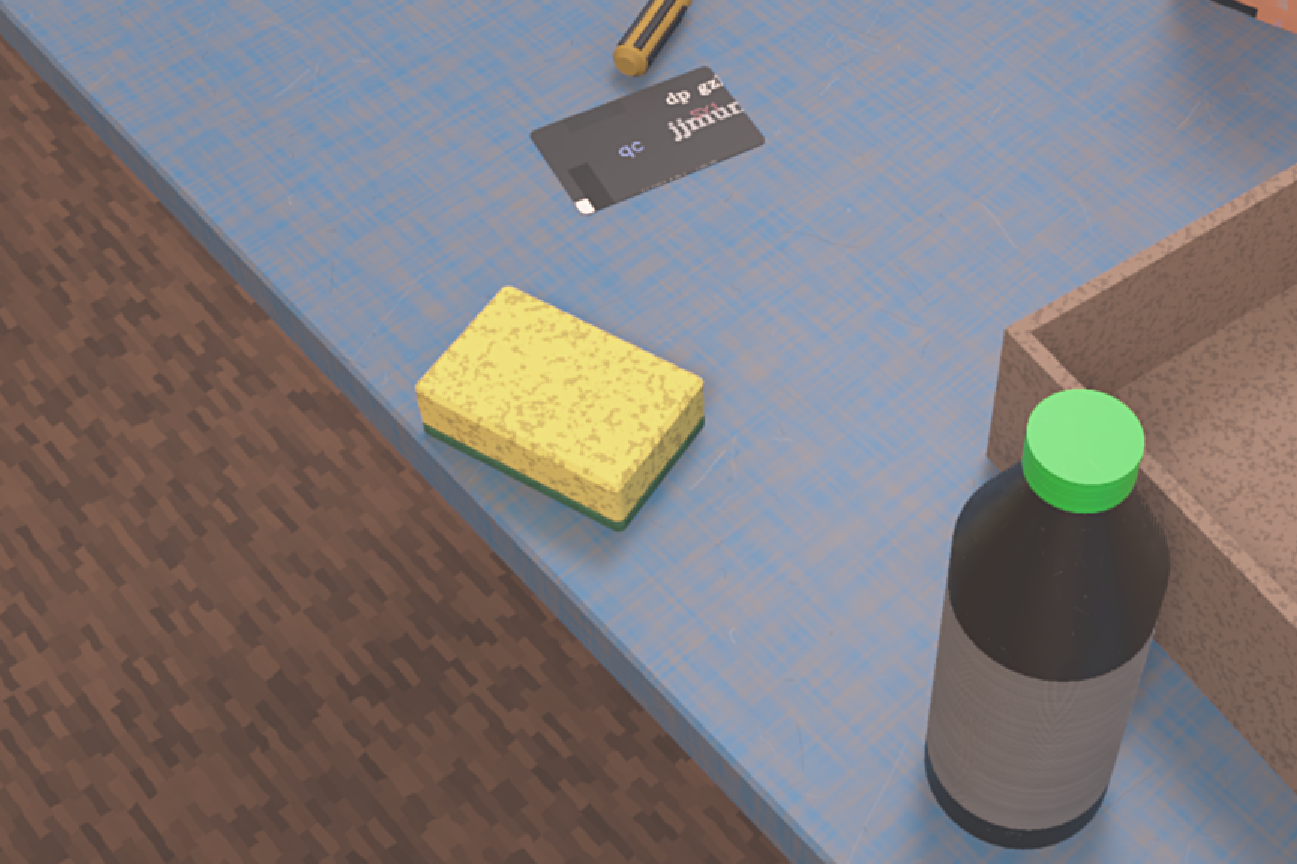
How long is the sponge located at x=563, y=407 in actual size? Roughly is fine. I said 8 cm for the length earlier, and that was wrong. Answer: 9 cm
